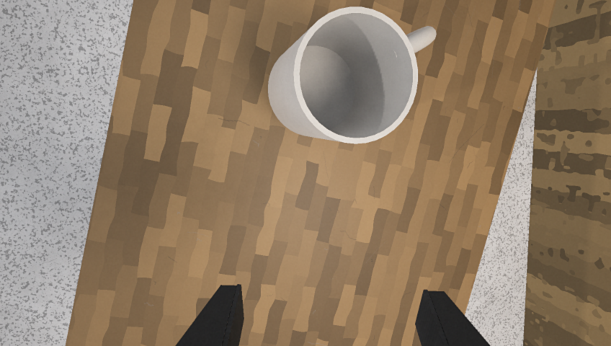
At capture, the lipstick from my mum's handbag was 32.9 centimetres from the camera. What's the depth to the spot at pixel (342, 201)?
29.1 centimetres
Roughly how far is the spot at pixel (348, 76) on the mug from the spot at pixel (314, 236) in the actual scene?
12.8 centimetres
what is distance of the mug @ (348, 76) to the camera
27.3 centimetres
